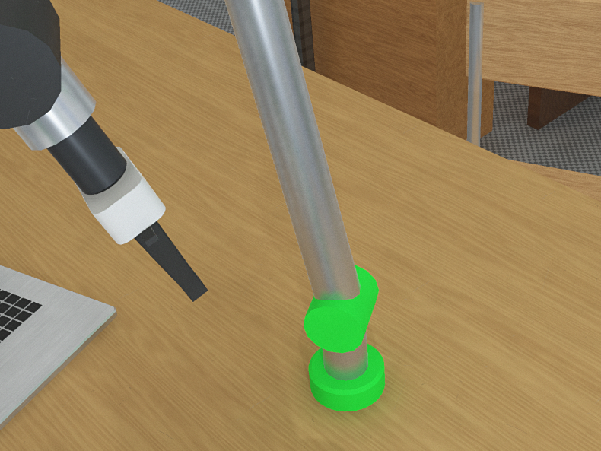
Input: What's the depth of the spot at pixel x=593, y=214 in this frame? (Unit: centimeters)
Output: 133.5 centimetres
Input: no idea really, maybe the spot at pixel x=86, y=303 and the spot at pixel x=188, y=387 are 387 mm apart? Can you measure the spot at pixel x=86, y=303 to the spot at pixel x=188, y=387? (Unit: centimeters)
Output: 21 centimetres
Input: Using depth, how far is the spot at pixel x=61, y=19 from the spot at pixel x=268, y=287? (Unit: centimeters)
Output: 104 centimetres
